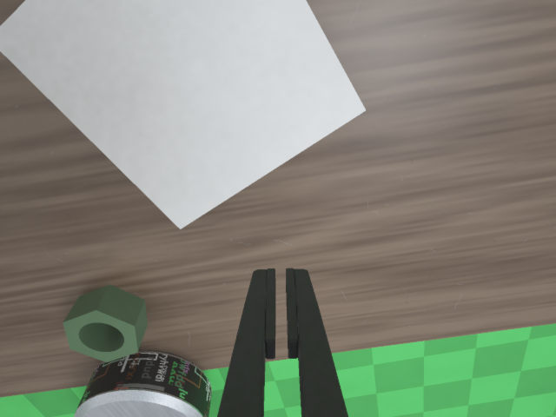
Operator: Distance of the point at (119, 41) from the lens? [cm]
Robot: 13.6
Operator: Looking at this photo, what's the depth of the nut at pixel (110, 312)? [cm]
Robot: 19.3
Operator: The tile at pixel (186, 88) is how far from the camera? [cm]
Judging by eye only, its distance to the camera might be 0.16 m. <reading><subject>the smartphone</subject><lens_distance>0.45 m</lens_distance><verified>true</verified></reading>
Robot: 14.6
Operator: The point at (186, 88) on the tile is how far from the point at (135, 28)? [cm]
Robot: 2.8
